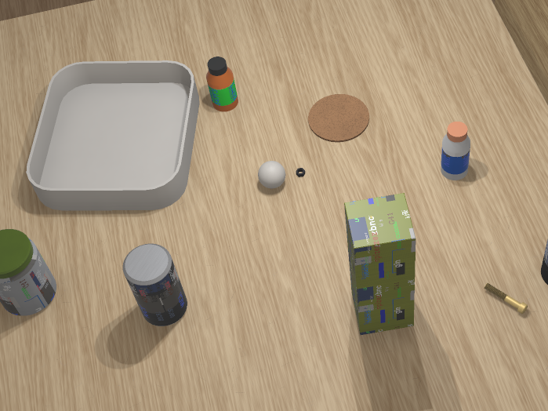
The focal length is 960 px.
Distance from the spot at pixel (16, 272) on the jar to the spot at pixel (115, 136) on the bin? about 0.35 m
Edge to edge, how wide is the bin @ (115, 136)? about 0.26 m
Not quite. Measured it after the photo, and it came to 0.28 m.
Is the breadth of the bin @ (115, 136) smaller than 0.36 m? yes
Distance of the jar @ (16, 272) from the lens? about 1.42 m
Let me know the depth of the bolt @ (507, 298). about 1.48 m
